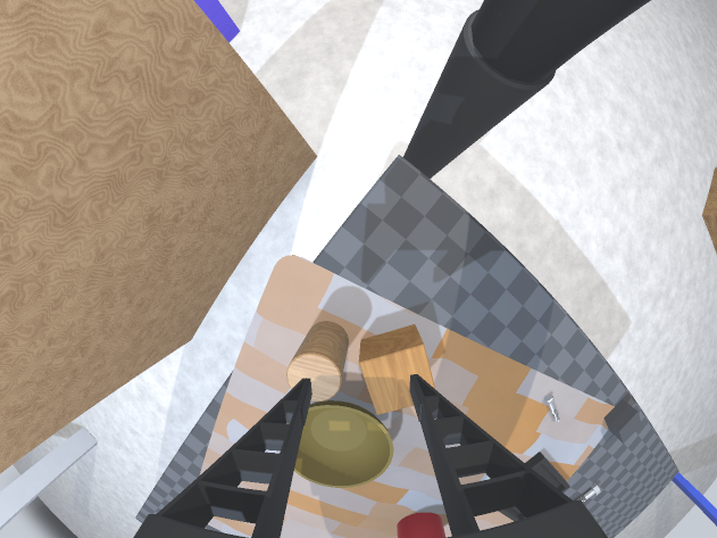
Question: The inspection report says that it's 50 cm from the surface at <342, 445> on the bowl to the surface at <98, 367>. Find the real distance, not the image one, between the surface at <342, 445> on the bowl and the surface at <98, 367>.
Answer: 50 cm

